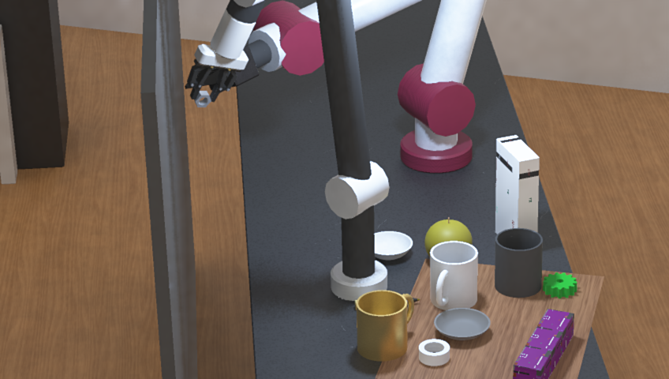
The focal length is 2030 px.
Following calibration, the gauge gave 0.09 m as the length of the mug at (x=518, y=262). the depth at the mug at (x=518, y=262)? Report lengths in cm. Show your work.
True size: about 9.0 cm, as given
Edges: (518, 228), (518, 297)
Apparent size = 297 - 228 = 69 px
Depth = focal length * true size / apparent size = 2030 * 9.0 / 69 = 264.8 cm
